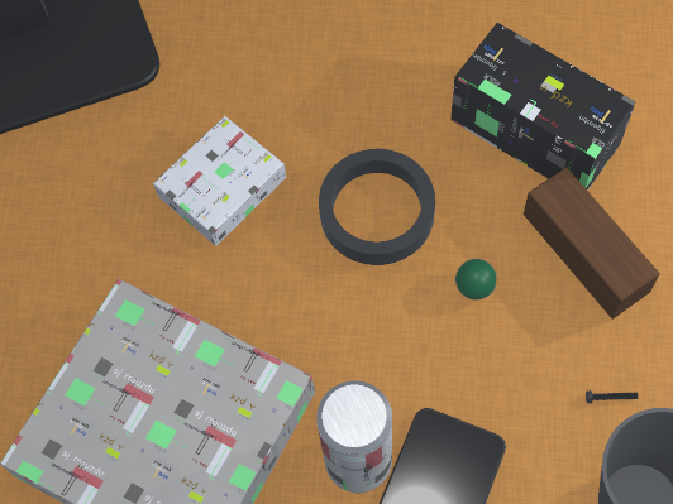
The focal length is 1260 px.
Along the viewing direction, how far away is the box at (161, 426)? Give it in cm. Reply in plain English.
The camera is separated from the box at (161, 426) by 97 centimetres.
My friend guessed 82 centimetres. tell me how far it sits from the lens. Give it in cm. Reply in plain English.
Relative to the camera, the box at (161, 426) sits at a depth of 97 centimetres.
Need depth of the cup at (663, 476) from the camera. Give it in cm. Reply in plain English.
The cup at (663, 476) is at a depth of 98.3 centimetres.
